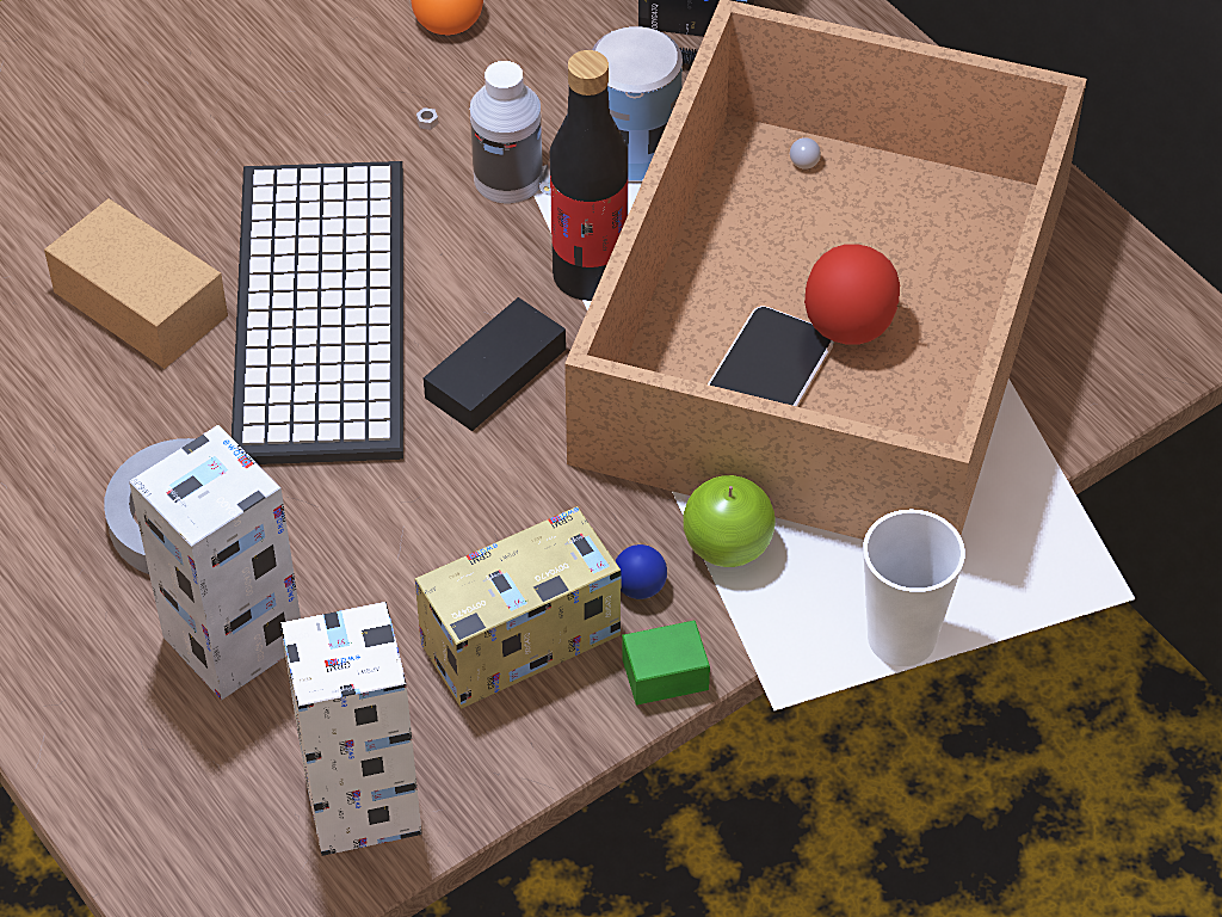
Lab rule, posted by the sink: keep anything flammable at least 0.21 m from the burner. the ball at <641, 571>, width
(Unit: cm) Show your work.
Distance from the camera ≈ 209.5 cm
Endpoints: (620, 575), (666, 567)
Apparent size = √((666 - 620)² + (575 - 567)²) = 47 px
Focal length ≈ 2900 px
Actual size = distance from the camera × apparent size / focal length = 209.5 × 47 / 2900 = 3.4 cm
